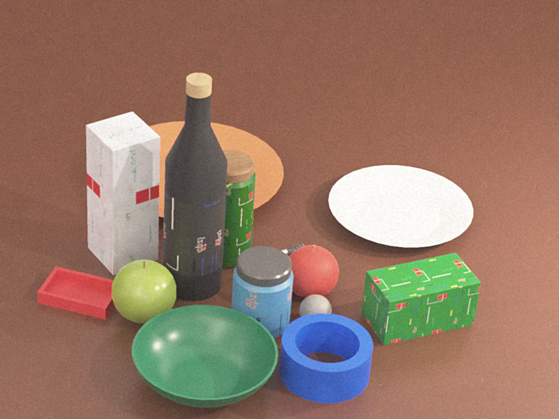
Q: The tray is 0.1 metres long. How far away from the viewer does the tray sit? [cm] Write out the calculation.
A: Actual span ≈ 10.0 cm, as given
Endpoints: (43, 283), (112, 300)
Span in the image = √((112 − 43)² + (300 − 283)²) = 71 px
Focal length ≈ 1500 px
Depth = focal length × actual span / span in the image = 1500 × 10.0 / 71 = 211.3 cm
